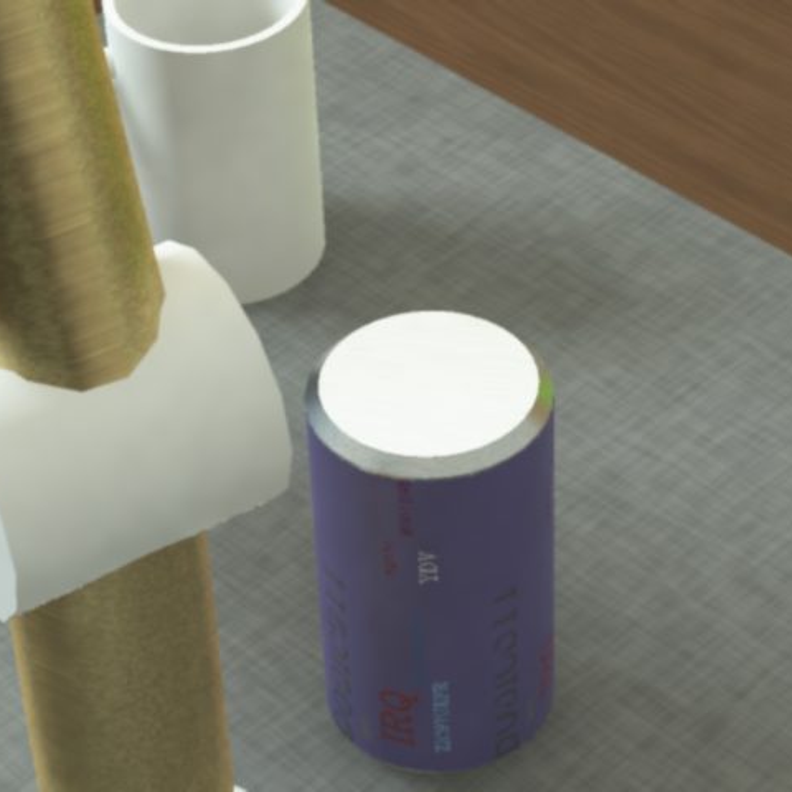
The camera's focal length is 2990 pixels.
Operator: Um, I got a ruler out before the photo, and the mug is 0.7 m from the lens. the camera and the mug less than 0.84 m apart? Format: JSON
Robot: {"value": true}
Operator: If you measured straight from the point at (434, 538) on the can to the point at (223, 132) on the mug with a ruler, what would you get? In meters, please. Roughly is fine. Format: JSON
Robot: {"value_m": 0.16}
